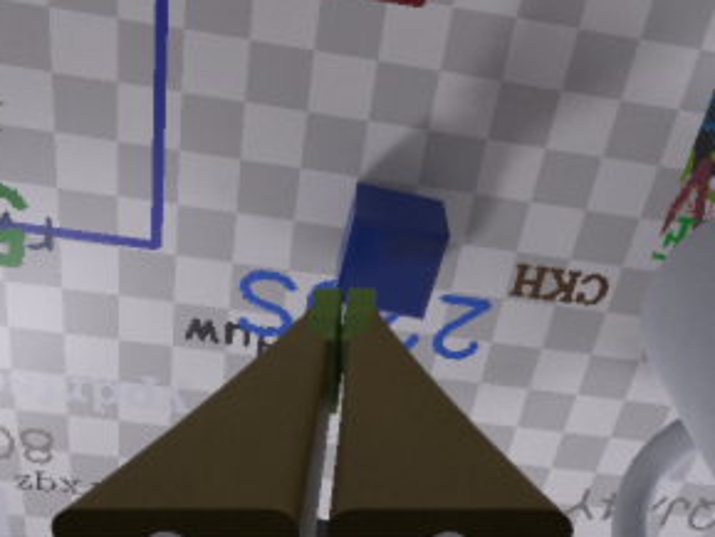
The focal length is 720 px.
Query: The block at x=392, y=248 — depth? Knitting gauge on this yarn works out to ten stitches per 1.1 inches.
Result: 6.5 inches.
